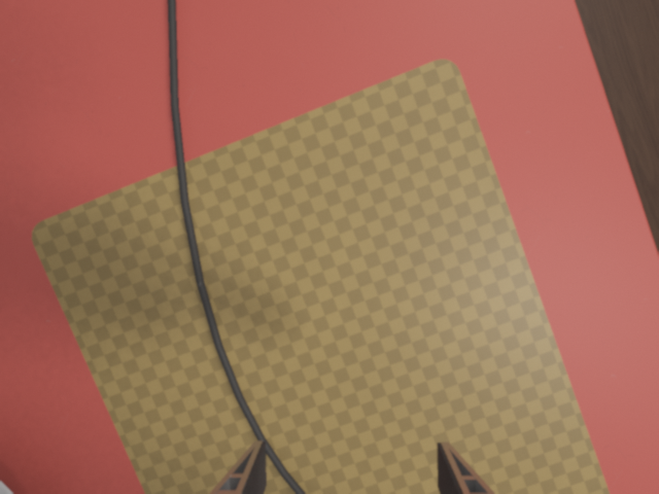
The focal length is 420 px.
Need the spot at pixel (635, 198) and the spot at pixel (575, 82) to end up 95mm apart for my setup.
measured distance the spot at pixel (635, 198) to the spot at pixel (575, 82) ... 82mm
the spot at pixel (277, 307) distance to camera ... 278mm
